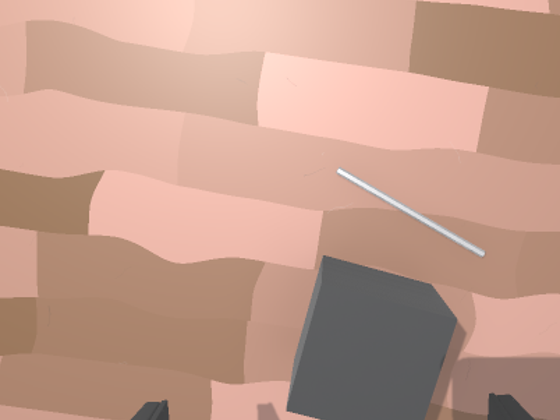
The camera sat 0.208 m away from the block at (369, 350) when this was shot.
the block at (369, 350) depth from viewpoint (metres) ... 0.208
